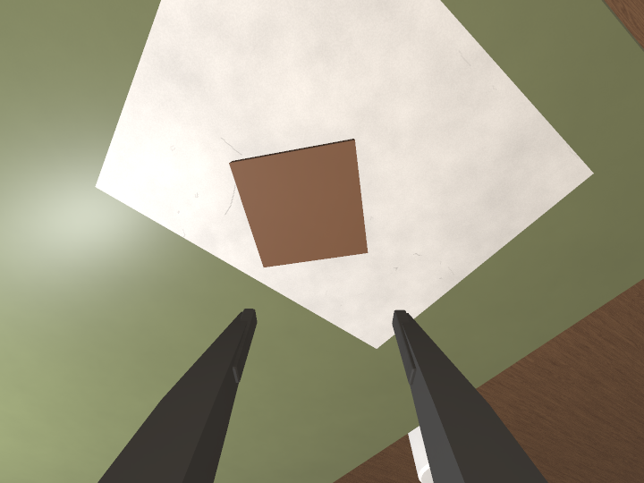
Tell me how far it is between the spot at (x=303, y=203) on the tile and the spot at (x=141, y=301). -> 177 millimetres.
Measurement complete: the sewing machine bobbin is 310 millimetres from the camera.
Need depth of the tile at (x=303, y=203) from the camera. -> 189 millimetres.
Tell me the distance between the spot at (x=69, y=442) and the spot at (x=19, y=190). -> 363 millimetres.
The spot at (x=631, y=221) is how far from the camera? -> 197 millimetres.
